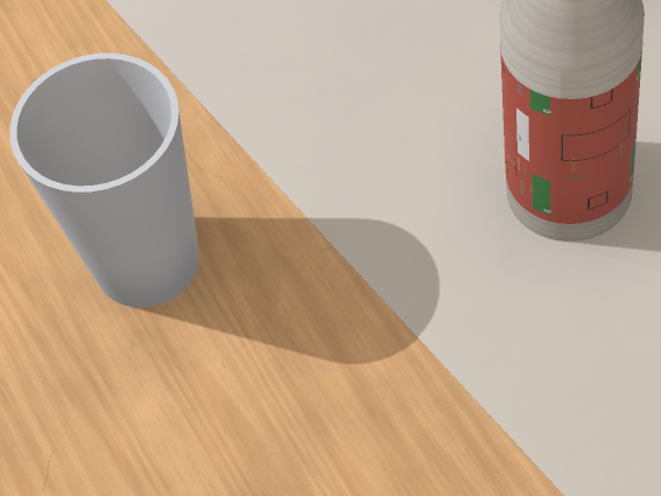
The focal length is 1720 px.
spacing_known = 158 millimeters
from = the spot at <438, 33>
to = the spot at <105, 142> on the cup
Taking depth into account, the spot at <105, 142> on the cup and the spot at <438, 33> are 158 millimeters apart.
